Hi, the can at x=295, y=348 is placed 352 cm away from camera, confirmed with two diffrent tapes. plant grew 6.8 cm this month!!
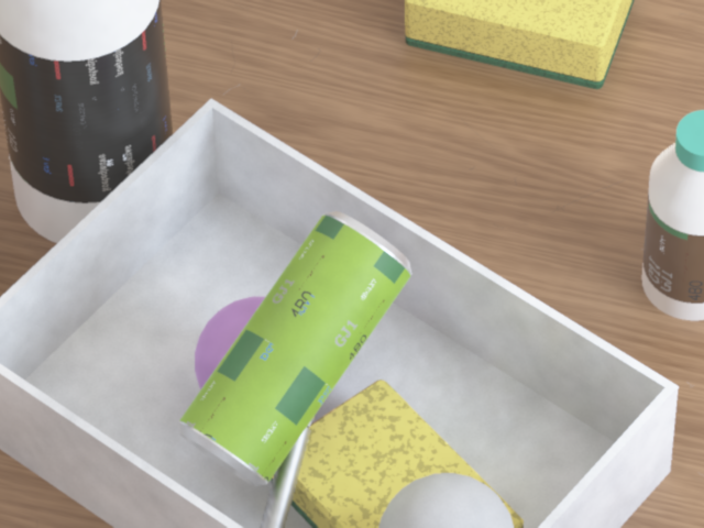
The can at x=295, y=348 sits 352 cm from the camera.
